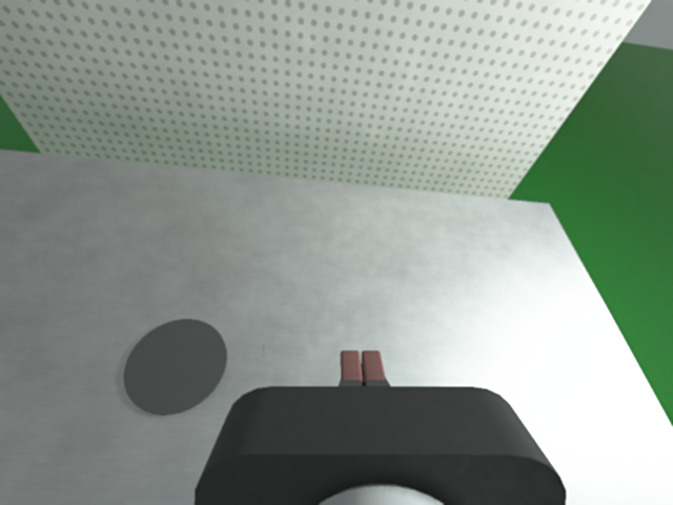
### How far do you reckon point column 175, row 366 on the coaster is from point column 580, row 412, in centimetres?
42.8 cm

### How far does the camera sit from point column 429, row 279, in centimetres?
43.8 cm

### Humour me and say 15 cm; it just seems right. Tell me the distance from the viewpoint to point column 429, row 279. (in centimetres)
43.8 cm

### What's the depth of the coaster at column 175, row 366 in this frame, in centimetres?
32.9 cm

